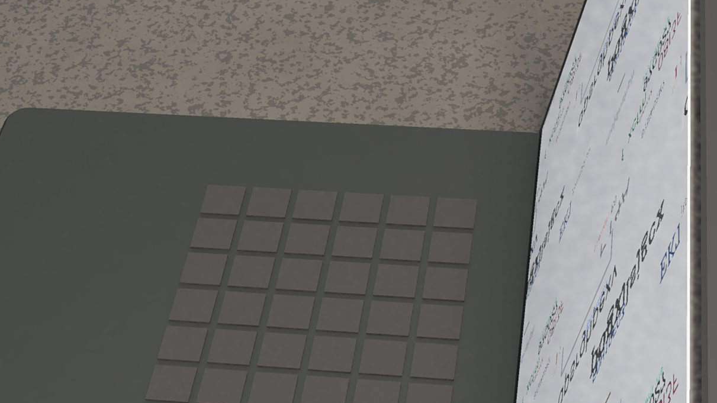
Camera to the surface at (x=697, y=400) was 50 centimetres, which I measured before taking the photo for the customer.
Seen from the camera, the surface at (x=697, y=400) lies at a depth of 50 centimetres.
